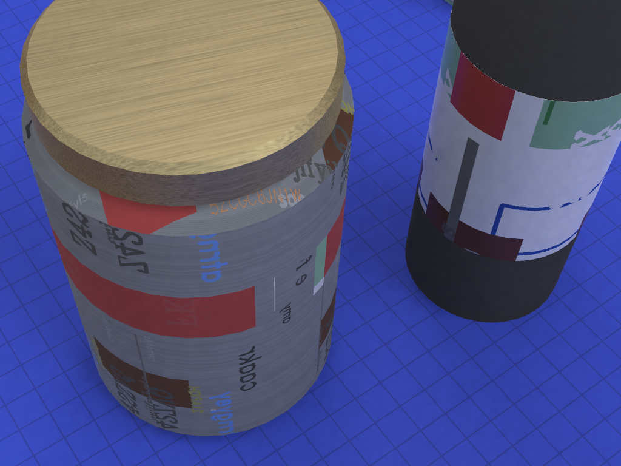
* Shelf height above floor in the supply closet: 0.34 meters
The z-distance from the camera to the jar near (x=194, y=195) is 0.207 meters.
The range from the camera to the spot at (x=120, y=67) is 0.218 meters.
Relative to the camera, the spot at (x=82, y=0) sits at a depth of 0.232 meters.
